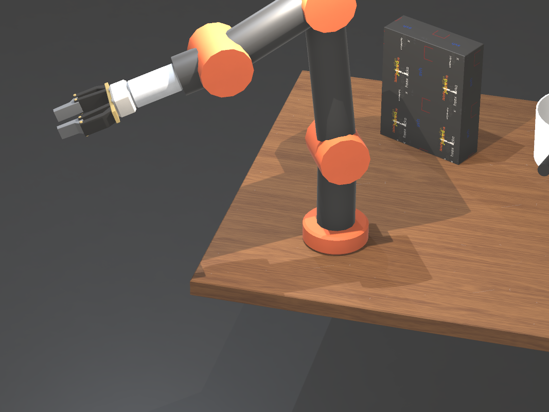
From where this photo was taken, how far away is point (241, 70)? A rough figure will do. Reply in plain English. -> In camera coordinates, point (241, 70) has a depth of 3.4 meters.
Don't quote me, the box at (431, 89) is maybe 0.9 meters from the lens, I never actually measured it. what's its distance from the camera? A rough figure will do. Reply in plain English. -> The range from the camera to the box at (431, 89) is 3.8 meters.
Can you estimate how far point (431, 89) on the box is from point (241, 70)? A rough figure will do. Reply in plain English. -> Between point (431, 89) on the box and point (241, 70), the distance is 0.6 meters.
